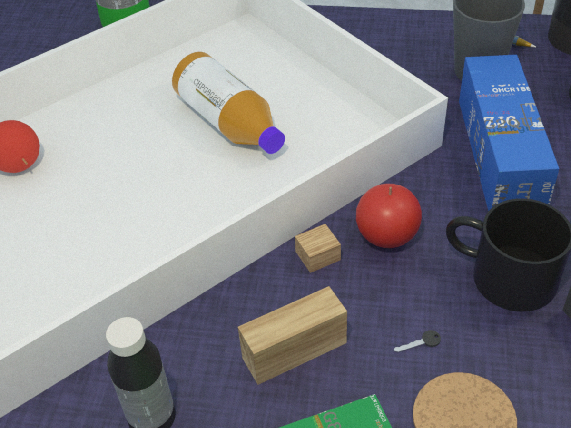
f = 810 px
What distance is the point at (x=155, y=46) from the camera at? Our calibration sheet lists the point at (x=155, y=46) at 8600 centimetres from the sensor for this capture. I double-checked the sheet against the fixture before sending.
Roughly 114.2 centimetres. The 8600 centimetres figure must have the wrong number or unit.

